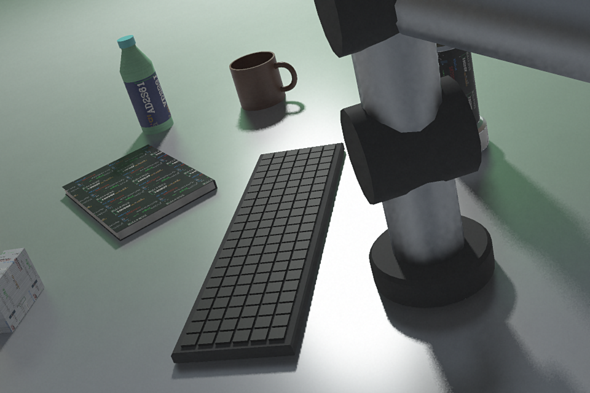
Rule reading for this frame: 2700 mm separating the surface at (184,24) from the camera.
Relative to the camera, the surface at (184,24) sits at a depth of 2700 mm.
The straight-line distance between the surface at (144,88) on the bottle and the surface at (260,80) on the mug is 281 mm.
